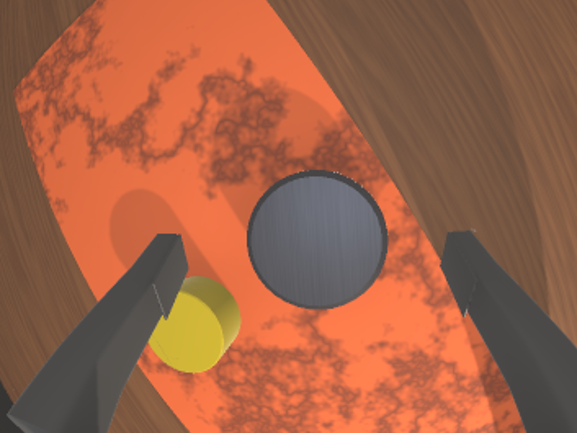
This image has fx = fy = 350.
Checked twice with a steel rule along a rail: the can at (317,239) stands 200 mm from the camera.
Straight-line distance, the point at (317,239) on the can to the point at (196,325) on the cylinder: 96 mm.
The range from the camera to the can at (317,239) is 200 mm.
